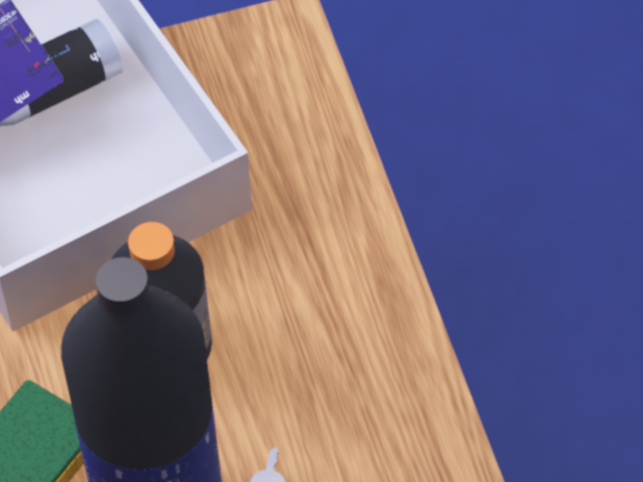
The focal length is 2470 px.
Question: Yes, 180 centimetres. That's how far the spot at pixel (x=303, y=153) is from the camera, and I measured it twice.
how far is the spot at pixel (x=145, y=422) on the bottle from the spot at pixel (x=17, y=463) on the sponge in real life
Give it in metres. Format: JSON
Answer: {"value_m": 0.22}

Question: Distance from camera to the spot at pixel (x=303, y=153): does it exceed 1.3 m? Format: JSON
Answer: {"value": true}

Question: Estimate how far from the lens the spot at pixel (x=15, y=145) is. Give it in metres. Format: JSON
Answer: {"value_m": 1.81}

